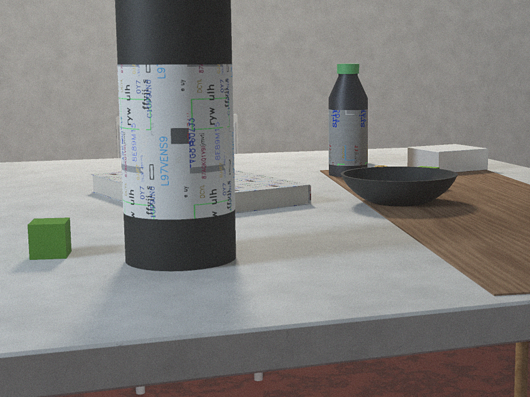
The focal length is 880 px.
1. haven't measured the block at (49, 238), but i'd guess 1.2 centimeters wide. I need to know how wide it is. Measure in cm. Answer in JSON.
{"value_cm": 3.2}
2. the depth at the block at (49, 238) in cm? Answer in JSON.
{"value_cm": 70.6}
